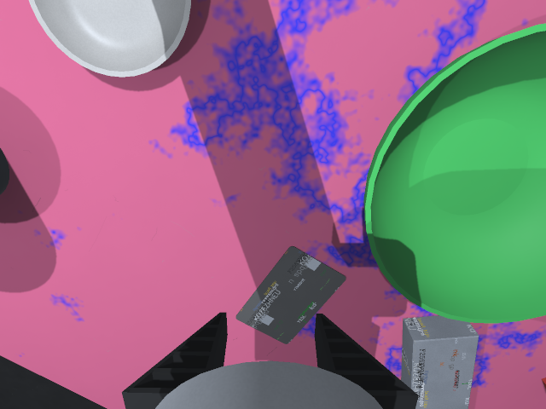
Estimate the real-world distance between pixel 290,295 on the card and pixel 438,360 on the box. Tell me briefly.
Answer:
Looks like 12.7 cm.
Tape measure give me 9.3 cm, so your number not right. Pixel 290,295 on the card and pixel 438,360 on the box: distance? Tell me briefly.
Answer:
9.3 cm, as you mentioned.
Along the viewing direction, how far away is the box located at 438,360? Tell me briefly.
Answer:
19.6 cm from the camera.
